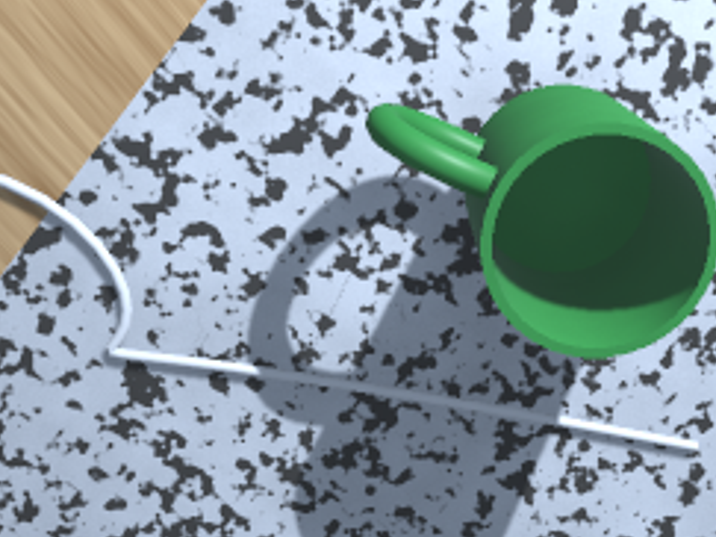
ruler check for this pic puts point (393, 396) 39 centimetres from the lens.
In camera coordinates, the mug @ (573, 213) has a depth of 36.8 centimetres.
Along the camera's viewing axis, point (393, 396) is 39 centimetres out.
